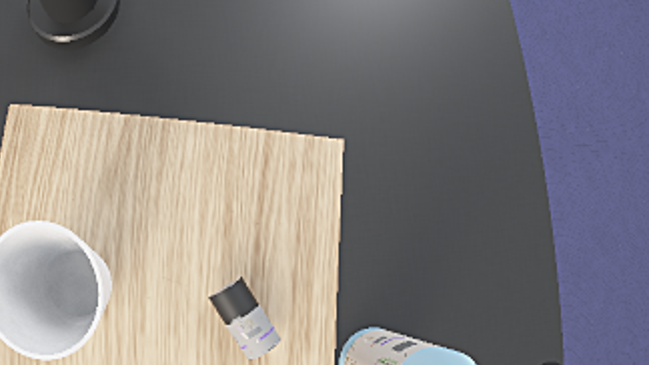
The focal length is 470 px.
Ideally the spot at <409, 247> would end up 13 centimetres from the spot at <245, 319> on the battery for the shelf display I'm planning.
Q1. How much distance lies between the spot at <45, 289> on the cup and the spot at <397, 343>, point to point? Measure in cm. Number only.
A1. 28.8

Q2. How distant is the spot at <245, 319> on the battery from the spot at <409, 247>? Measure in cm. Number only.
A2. 17.4

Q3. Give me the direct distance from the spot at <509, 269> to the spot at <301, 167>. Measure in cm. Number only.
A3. 24.8

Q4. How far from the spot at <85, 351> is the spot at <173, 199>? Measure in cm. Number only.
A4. 15.3

